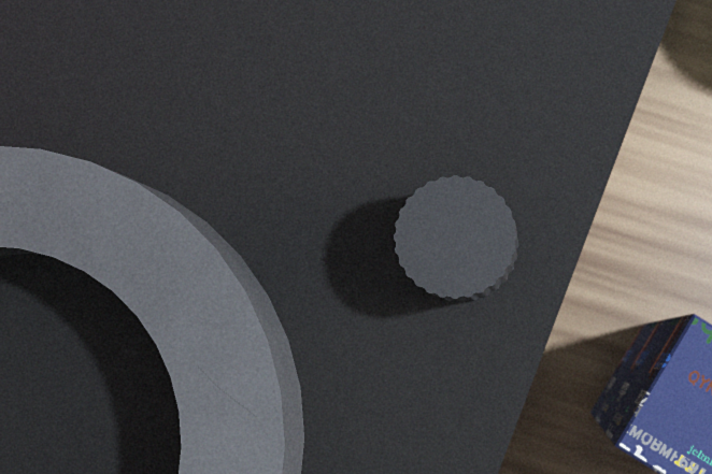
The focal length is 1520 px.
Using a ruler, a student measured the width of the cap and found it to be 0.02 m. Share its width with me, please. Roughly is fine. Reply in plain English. The cap has a width of 0.02 m.
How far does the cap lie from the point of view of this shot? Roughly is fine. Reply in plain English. Seen from the camera, the cap lies at a depth of 0.25 m.
